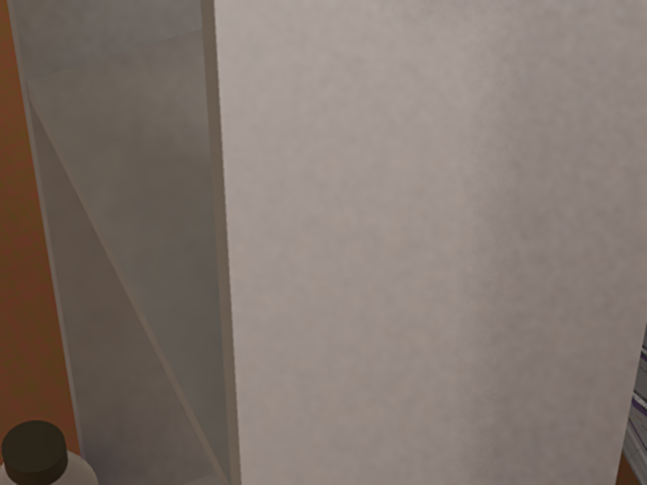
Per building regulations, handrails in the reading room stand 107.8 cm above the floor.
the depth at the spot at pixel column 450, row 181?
57.4 cm
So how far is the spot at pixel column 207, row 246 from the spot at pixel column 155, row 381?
24.9 cm
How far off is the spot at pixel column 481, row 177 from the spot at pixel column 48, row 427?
40.1 cm
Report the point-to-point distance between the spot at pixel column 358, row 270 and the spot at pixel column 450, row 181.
3.9 cm
